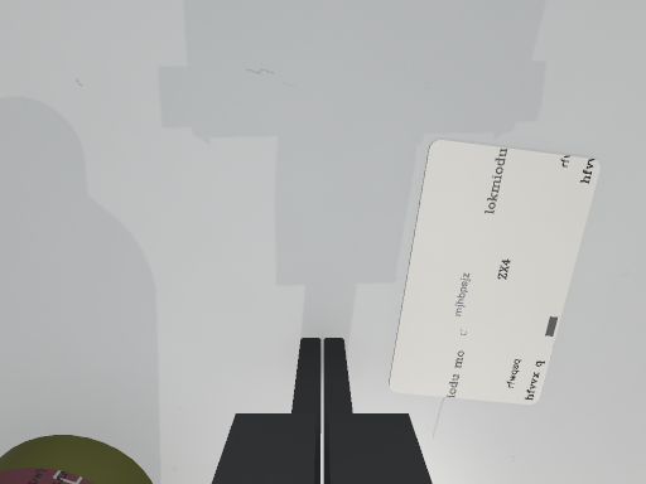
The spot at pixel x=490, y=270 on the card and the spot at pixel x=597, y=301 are 4 cm apart.
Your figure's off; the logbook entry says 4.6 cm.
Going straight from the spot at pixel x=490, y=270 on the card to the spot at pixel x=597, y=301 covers 4.6 cm.
